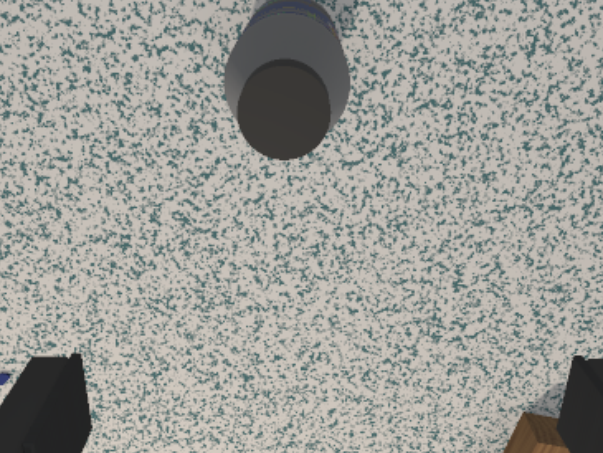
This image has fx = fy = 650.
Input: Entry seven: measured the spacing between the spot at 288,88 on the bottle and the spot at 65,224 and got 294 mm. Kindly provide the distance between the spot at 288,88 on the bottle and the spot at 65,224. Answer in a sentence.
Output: The direct distance between the spot at 288,88 on the bottle and the spot at 65,224 works out to 294 mm.
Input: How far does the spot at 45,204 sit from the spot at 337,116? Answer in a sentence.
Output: Measured in 3D, the distance from the spot at 337,116 to the spot at 45,204 is 271 mm.
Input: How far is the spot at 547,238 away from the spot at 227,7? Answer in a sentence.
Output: Going straight from the spot at 547,238 to the spot at 227,7 covers 288 mm.
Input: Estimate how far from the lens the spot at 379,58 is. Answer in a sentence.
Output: The camera sees the spot at 379,58 at a depth of 445 mm.
